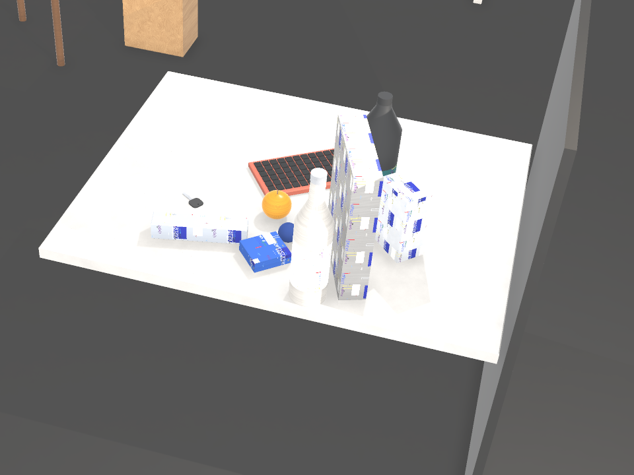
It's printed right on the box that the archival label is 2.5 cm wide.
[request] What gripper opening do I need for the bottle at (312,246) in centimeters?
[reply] approximately 7 cm
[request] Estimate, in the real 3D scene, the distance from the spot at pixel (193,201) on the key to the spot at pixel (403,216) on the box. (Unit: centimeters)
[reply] approximately 48 cm
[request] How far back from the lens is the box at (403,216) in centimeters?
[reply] approximately 205 cm
